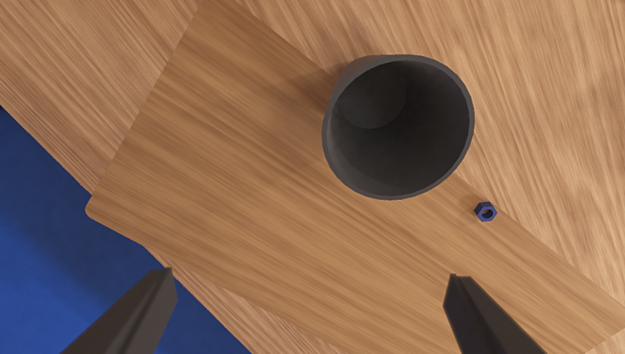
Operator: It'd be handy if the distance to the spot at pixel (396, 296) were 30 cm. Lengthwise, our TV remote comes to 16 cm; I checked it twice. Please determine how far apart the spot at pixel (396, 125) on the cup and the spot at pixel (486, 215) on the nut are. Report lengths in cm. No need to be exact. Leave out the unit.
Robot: 13
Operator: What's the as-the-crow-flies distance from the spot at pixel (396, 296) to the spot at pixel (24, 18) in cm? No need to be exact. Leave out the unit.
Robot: 40
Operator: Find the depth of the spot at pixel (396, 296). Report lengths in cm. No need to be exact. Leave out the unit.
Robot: 39
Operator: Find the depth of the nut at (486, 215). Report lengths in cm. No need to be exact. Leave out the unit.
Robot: 34
